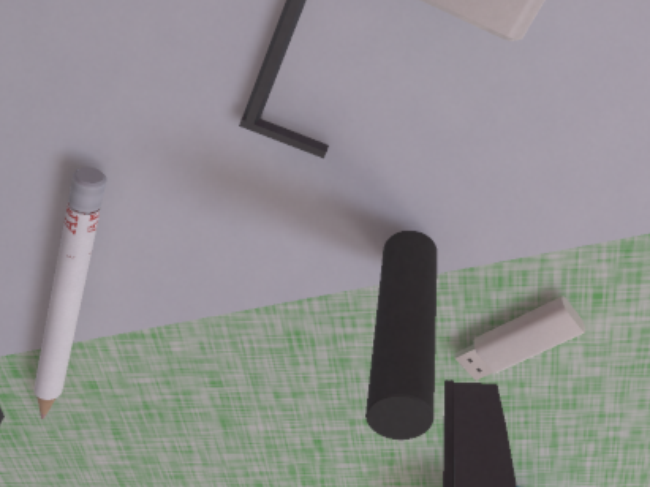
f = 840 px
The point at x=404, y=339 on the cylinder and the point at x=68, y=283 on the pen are 125 millimetres apart.
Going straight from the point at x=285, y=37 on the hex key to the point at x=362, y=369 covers 140 millimetres.
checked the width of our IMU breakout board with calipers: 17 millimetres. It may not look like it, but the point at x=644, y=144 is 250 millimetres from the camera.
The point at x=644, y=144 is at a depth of 250 millimetres.
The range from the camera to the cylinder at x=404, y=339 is 241 millimetres.
